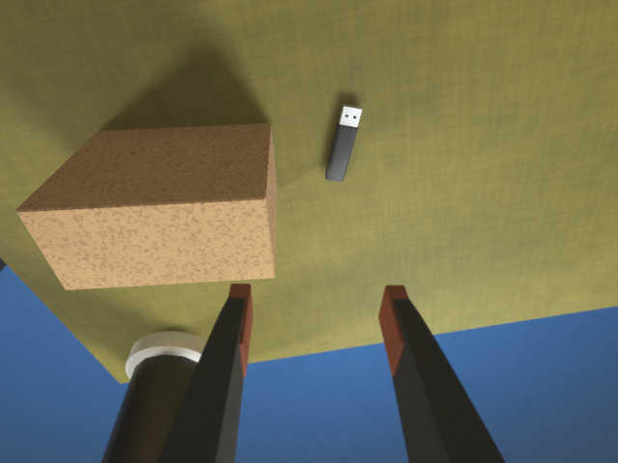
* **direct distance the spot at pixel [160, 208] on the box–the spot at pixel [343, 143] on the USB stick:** 4.9 inches
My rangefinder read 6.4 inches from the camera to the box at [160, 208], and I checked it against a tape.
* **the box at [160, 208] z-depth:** 6.4 inches
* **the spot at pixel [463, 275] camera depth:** 13 inches
